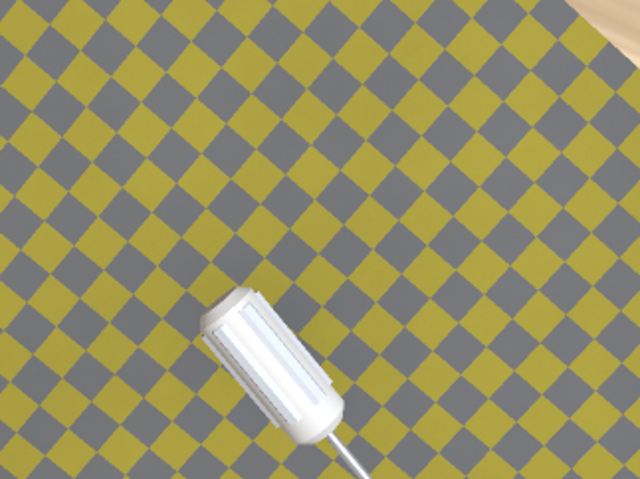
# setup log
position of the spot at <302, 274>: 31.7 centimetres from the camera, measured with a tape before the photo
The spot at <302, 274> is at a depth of 31.7 centimetres.
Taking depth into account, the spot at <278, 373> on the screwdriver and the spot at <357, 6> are 13.5 centimetres apart.
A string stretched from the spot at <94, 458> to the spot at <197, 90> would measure 14.8 centimetres.
